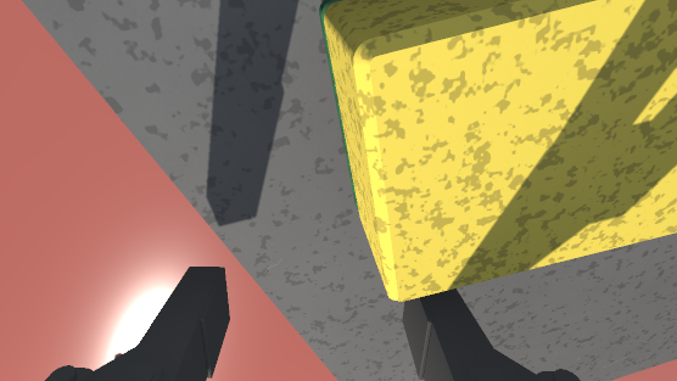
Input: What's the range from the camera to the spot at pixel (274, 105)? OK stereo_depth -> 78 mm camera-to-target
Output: 78 mm.
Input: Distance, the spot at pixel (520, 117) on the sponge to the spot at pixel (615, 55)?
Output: About 13 mm.
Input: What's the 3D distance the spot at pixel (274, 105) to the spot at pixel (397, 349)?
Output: About 108 mm.
